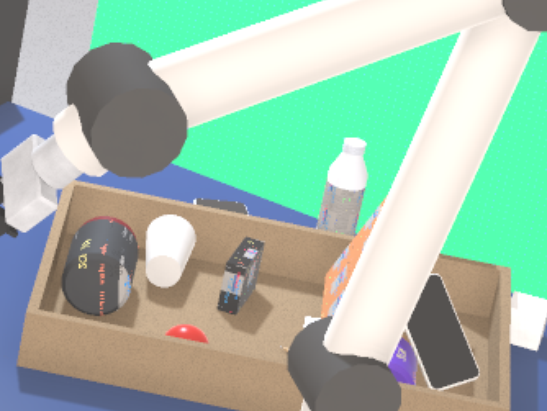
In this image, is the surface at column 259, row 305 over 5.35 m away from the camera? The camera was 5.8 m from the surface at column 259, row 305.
yes

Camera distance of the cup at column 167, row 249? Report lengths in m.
5.75 m

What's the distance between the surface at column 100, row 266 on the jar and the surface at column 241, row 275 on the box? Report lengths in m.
0.26 m

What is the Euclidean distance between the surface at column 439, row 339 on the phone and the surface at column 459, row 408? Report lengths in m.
0.15 m

